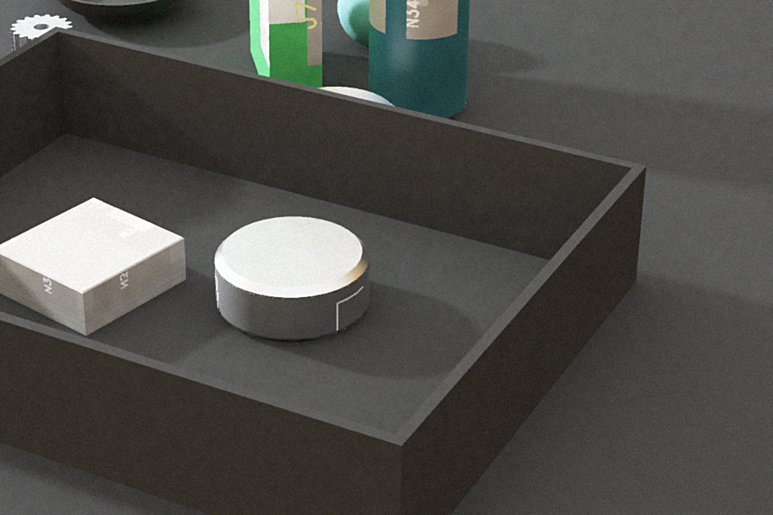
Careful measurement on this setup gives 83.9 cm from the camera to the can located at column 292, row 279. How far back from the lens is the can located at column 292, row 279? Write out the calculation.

Depth ≈ 83.9 cm (given)
No estimate is needed, so the answer is 83.9 cm.
